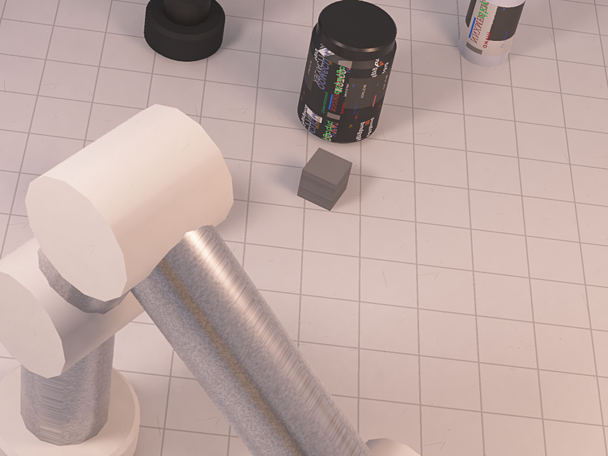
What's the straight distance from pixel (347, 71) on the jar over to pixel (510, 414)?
Roughly 13.7 in.
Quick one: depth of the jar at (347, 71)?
Roughly 53.7 in.
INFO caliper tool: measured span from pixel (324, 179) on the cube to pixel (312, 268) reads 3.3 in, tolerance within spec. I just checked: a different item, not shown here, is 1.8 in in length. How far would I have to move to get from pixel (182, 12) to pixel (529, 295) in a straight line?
Roughly 16.7 in.
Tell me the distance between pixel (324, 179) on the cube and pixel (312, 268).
3.3 in.
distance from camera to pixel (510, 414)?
Roughly 47.7 in.
